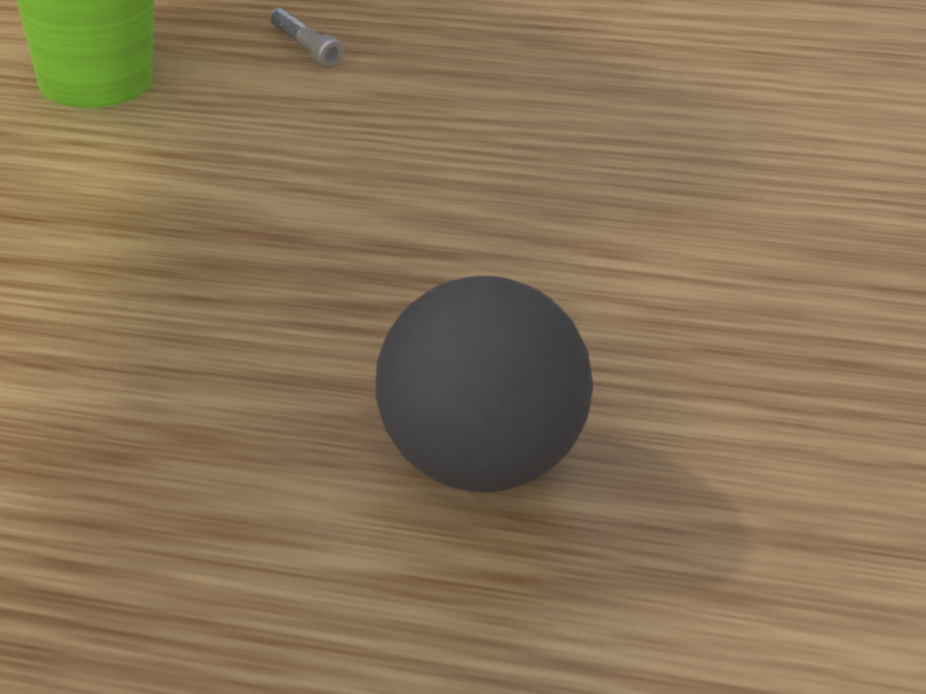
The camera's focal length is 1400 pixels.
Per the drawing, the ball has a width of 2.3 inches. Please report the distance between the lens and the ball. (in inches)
14.4
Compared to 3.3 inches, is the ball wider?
Nope.
